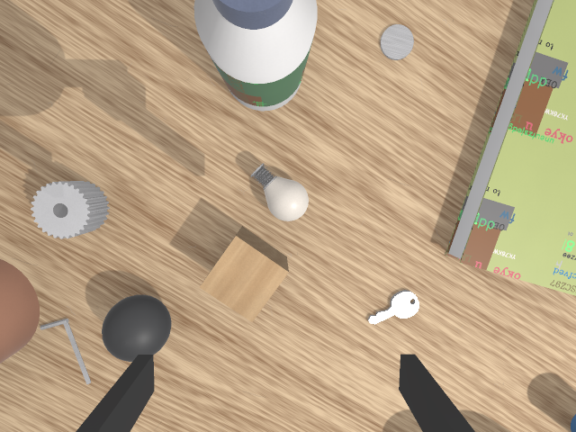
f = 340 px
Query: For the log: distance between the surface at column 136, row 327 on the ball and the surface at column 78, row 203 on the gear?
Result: My estimate is 7.9 centimetres.
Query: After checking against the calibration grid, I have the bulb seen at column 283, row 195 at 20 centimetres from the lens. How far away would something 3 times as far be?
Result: Going by the figure you gave, it's 60 centimetres.
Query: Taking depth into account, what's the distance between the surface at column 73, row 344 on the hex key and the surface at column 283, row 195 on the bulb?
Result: Straight line: 17.5 centimetres.
